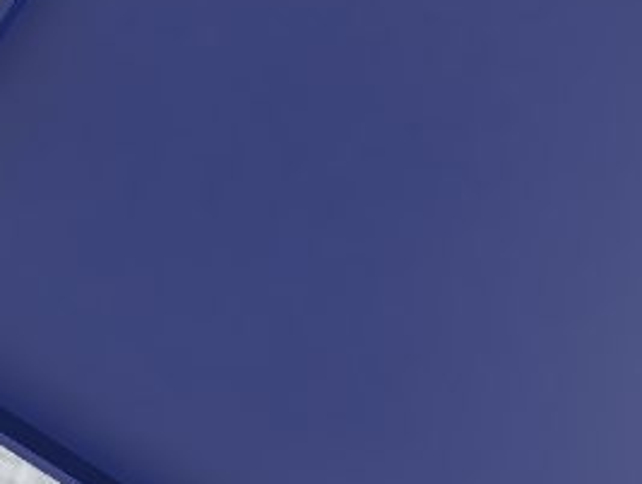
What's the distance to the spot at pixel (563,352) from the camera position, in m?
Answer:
0.232
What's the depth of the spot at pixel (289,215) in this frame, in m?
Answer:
0.225
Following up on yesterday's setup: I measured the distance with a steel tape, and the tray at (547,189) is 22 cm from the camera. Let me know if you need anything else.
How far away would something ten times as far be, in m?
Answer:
2.2
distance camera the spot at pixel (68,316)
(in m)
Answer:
0.228
